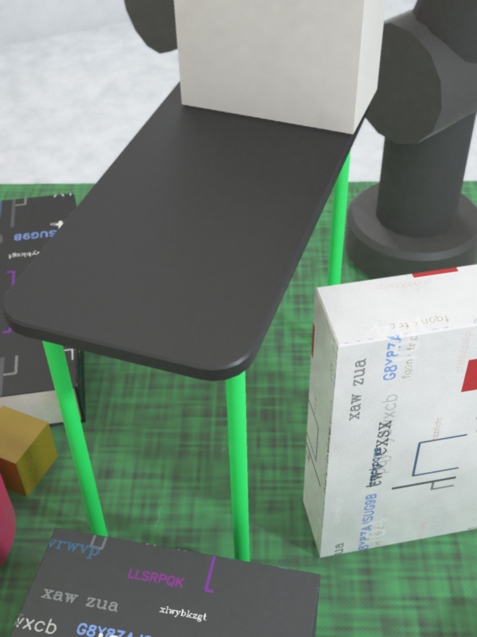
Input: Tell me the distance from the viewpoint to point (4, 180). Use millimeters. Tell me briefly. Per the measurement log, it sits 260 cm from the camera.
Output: 2600 millimetres.
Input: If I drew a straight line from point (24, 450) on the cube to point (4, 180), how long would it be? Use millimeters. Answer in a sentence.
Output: I get 2172 millimetres.
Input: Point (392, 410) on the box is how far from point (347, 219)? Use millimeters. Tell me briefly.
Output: 335 millimetres
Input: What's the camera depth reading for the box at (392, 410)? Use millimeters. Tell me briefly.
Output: 460 millimetres.
